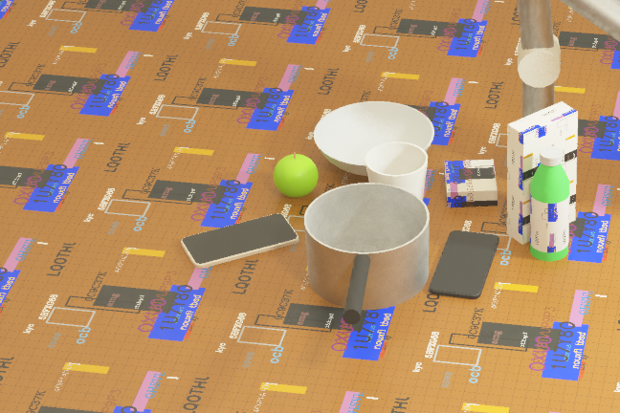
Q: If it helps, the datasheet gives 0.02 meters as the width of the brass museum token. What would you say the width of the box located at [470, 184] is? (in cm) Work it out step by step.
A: Distance ≈ 323.1 cm
Endpoints: (445, 184), (496, 182)
Span in the image = sqrt((496 - 445)^2 + (184 - 182)^2) = 51 px
Focal length ≈ 2240 px
True span = distance * span in the image / focal length = 323.1 * 51 / 2240 = 7.4 cm
